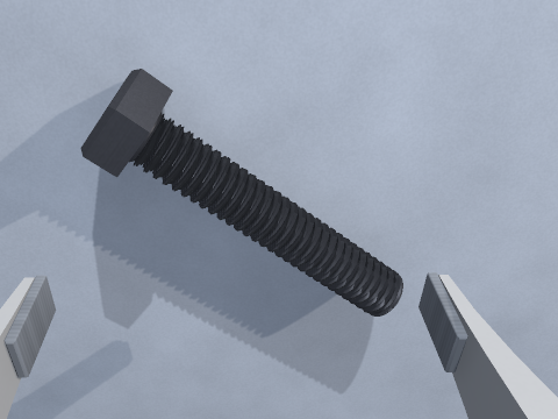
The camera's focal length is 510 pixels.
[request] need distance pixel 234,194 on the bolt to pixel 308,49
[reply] 4.2 cm.
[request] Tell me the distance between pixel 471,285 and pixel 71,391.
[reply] 15.3 cm.
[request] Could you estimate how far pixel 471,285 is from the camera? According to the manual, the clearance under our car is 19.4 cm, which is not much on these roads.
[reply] 17.8 cm.
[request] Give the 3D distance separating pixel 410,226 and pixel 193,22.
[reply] 9 cm.
